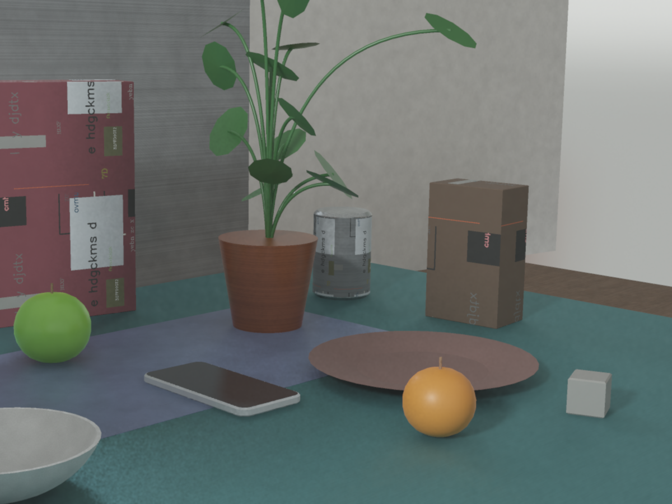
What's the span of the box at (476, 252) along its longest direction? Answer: 0.167 meters
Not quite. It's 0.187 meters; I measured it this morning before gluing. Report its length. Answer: 0.187 meters
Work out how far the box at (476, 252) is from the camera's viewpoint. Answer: 1.544 meters
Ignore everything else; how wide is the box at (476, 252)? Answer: 0.127 meters
